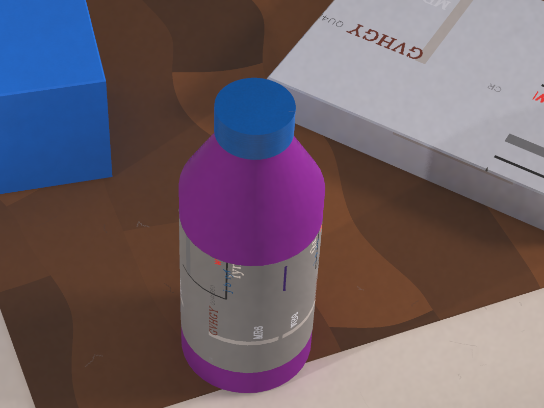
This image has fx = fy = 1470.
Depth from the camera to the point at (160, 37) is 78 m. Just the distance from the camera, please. About 77.8 cm, going by the photo. Is 78 m a typo?
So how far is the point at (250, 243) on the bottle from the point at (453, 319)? 14.4 cm
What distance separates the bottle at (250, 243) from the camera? 55.5 cm
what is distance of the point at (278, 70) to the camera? 72.9 cm
